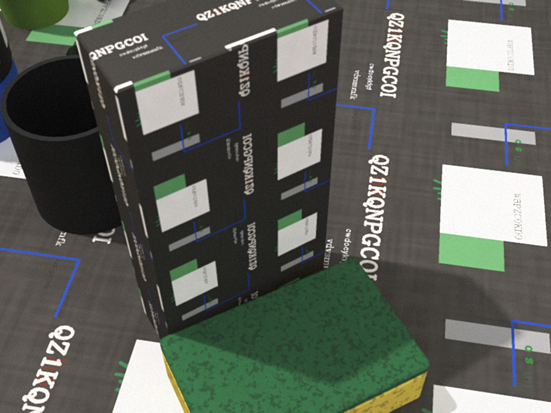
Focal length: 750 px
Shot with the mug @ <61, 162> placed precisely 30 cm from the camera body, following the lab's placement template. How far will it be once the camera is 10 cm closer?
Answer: That comes to 20 cm.
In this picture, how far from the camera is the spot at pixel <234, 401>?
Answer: The camera is 25.6 cm from the spot at pixel <234, 401>.
